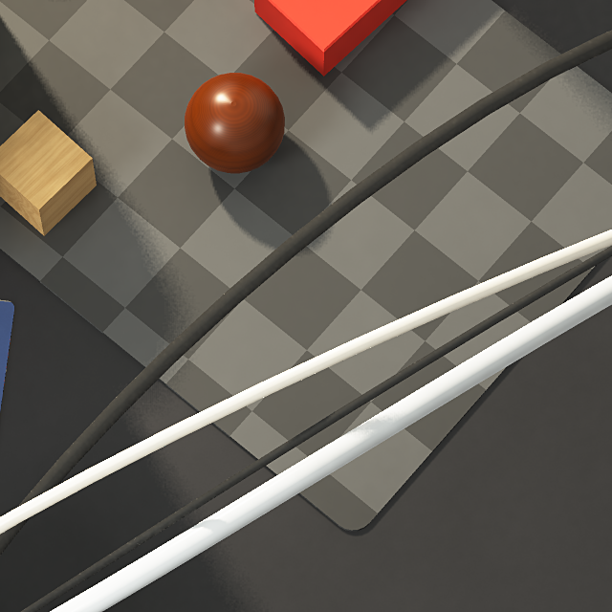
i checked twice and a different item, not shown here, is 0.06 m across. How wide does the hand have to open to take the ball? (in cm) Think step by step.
Depth ≈ 151.1 cm
Edge pixels: (185, 122), (284, 122)
Apparent span = 284 - 185 = 99 px
Focal length ≈ 3850 px
Actual span = depth * apparent span / focal length = 151.1 * 99 / 3850 = 3.9 cm
